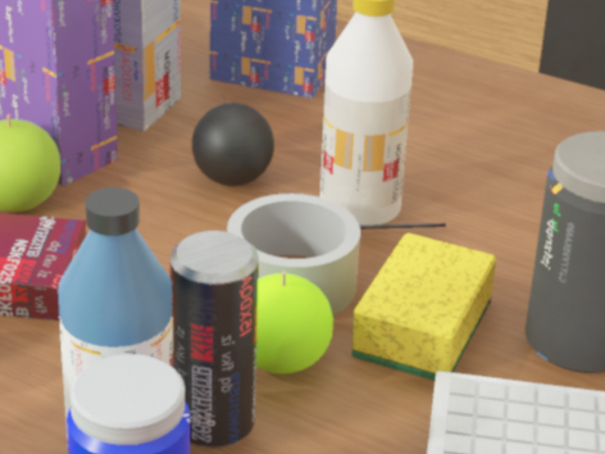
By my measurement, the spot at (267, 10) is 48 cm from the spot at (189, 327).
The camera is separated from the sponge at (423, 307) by 101 cm.
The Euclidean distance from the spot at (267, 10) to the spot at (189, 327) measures 48 cm.
